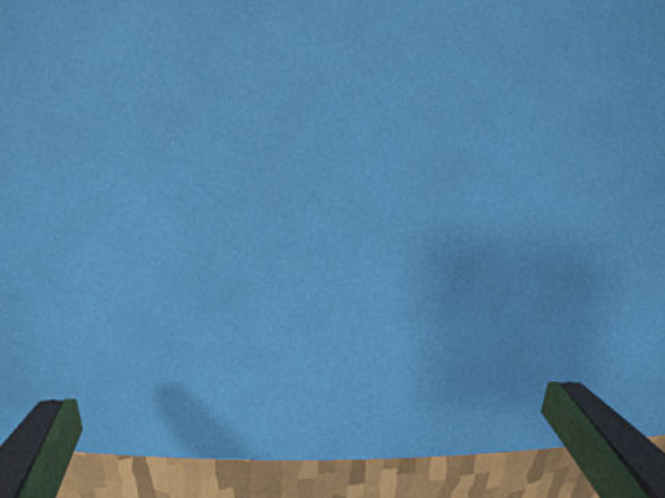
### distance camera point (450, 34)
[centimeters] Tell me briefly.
Approximately 10.2 cm.

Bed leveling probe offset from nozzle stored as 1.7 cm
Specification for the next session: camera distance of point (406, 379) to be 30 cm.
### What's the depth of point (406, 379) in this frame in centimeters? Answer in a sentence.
It's roughly 12.2 cm from the lens.

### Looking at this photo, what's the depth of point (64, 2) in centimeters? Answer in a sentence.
It's 9.2 cm away.

